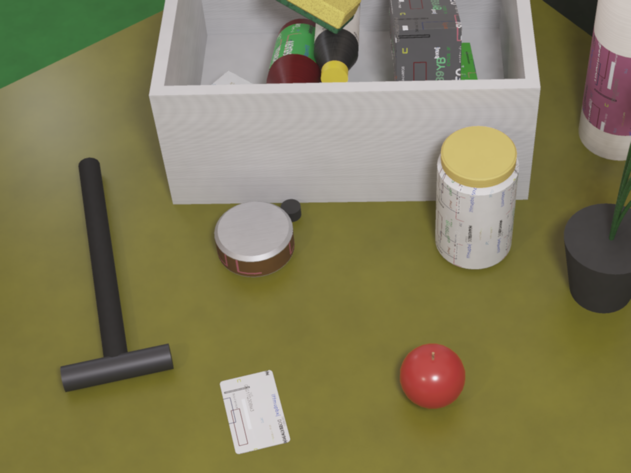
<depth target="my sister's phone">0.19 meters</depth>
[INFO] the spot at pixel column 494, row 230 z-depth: 1.3 meters.
